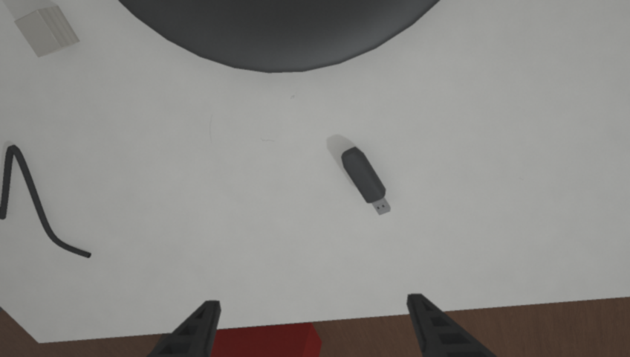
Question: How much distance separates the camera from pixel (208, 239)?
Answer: 30.5 centimeters

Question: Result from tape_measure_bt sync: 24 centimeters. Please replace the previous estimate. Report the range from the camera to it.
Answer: 24 centimeters

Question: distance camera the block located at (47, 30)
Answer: 17.1 centimeters

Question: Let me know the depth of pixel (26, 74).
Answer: 20.3 centimeters

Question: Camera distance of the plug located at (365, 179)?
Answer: 18.1 centimeters

